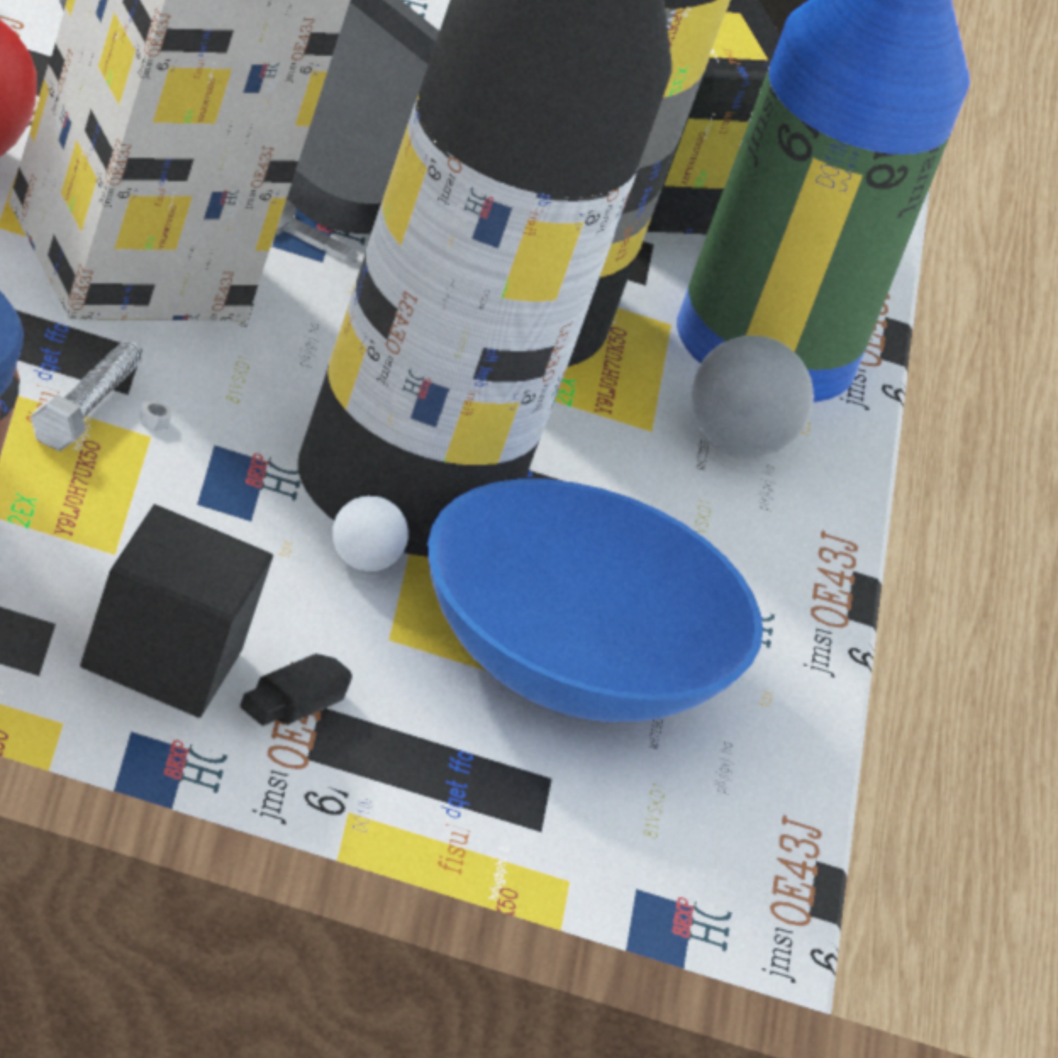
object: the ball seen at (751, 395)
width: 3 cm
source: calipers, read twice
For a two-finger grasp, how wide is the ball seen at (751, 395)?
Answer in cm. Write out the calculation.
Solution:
Actual size = 3.0 cm (from the question)
No estimate is needed, so the answer is 3.0 cm.
